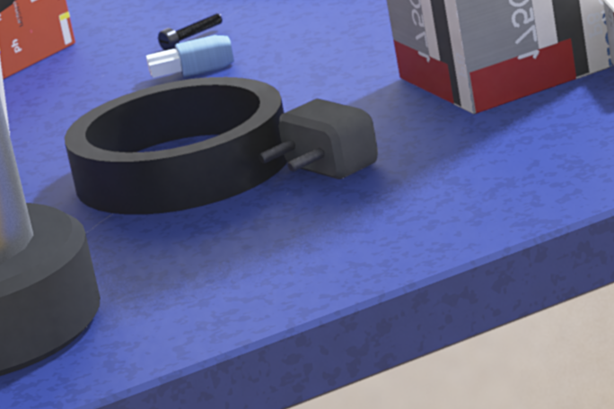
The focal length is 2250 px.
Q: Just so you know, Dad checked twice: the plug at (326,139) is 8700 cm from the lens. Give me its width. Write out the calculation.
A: 8700 cm can't be right, so I'll go by the picture.
Distance from the camera: about 93.0 cm
Opposite edges: (279, 129), (377, 150)
Span in the image = sqrt((377 - 279)^2 + (150 - 129)^2) = 100 px
Physical span = distance from the camera * span in the image / focal length = 93.0 * 100 / 2250 = 4.1 cm
